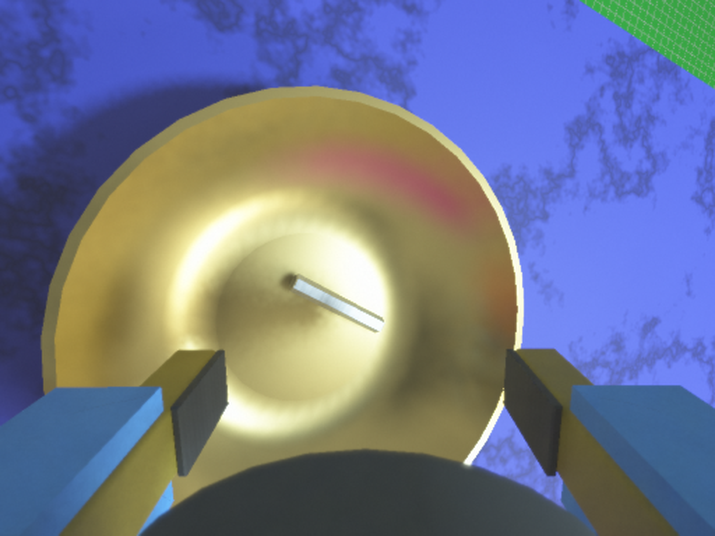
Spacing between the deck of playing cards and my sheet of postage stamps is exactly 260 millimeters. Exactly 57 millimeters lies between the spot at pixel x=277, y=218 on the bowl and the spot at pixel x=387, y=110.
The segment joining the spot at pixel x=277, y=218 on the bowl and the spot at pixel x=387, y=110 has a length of 57 millimeters.
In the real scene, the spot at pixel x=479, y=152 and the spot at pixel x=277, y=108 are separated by 107 millimeters, point to point.
